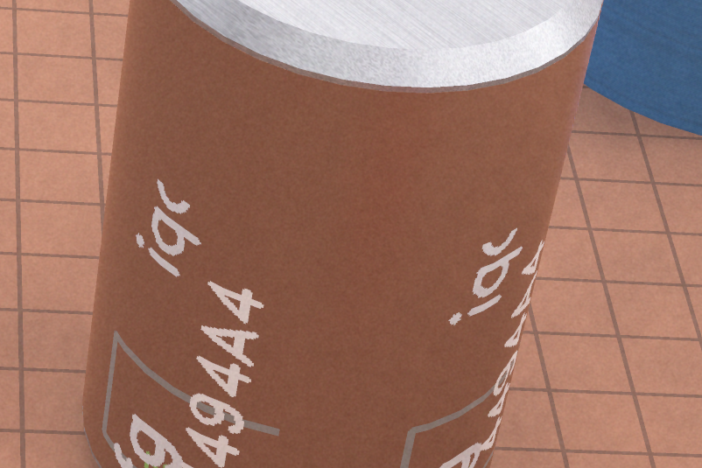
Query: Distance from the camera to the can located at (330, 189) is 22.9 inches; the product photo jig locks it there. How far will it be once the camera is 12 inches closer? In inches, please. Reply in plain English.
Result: Going by the figure you gave, it's 10.9 inches.
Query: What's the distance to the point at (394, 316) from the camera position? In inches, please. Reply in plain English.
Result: Along the camera's viewing axis, the point at (394, 316) is 23.8 inches out.
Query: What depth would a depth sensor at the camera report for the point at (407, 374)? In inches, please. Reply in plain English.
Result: Relative to the camera, the point at (407, 374) sits at a depth of 24.3 inches.
